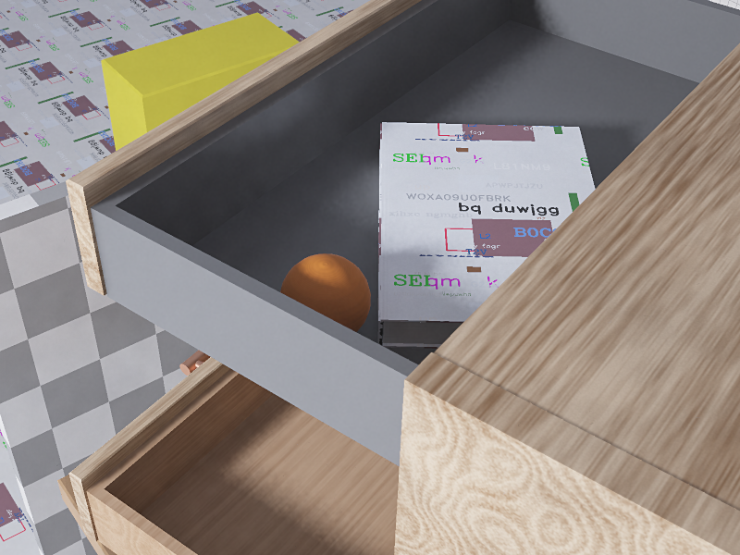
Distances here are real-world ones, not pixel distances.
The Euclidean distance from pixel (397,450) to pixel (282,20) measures 111.9 in.
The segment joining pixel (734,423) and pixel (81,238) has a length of 12.3 in.
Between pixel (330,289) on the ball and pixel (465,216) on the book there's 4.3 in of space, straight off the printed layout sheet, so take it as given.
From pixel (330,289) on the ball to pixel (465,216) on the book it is 4.3 in.
